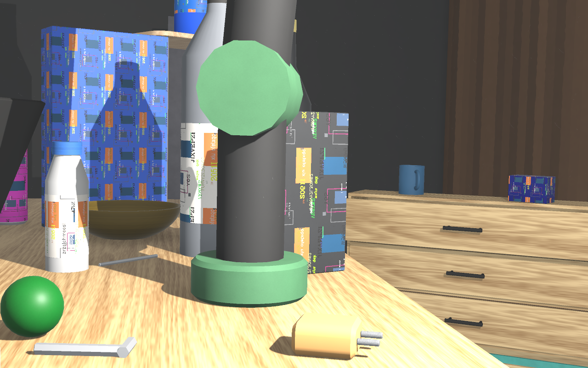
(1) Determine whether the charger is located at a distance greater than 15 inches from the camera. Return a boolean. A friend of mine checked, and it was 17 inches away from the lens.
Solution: True.
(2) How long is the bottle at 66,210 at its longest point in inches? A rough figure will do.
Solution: 5 inches.
